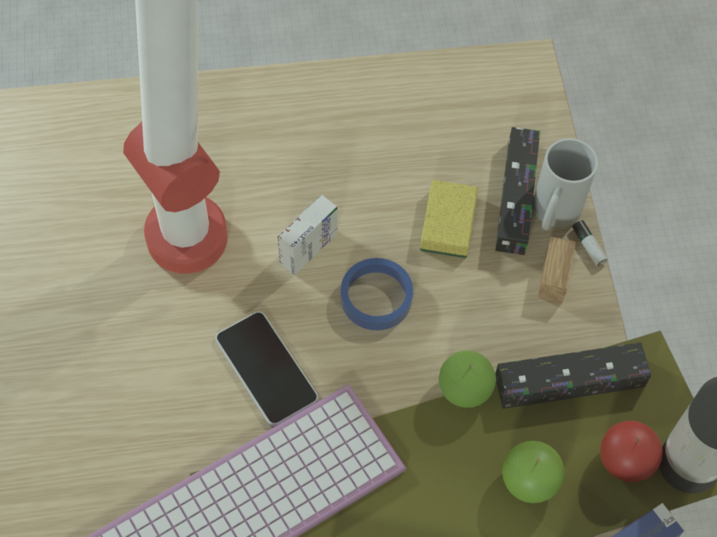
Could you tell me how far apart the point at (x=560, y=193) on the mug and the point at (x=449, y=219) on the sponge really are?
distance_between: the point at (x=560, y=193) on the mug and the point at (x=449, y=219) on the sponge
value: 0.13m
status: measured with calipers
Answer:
0.13m
